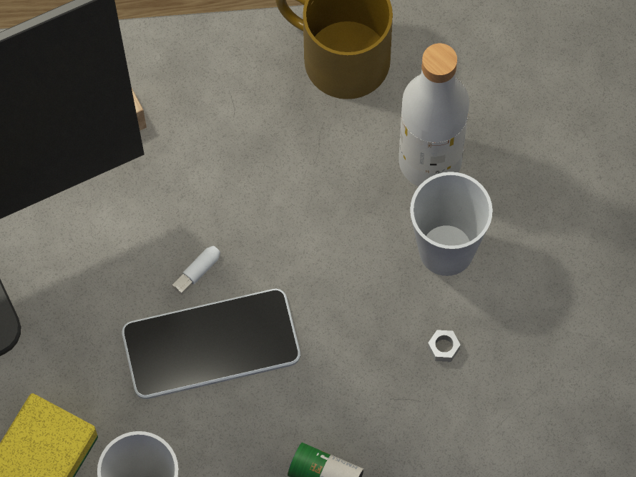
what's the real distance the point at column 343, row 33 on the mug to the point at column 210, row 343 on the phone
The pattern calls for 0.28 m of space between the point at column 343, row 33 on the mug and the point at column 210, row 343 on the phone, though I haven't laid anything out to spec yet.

0.34 m

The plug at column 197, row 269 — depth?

2.32 m

